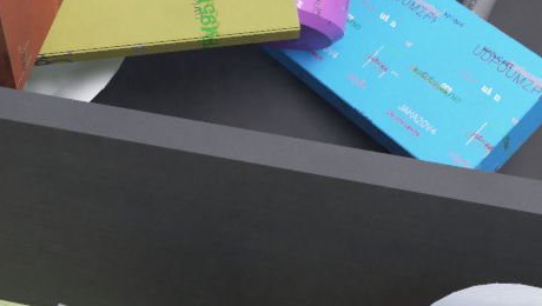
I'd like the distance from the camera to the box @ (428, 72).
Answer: The camera is 56.4 centimetres from the box @ (428, 72).
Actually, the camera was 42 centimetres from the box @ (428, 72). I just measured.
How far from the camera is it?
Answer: Depth: 42 centimetres.
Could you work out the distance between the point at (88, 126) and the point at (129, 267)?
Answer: 9.7 centimetres
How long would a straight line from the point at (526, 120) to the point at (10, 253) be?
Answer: 22.1 centimetres
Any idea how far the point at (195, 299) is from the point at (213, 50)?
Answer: It comes to 15.8 centimetres.
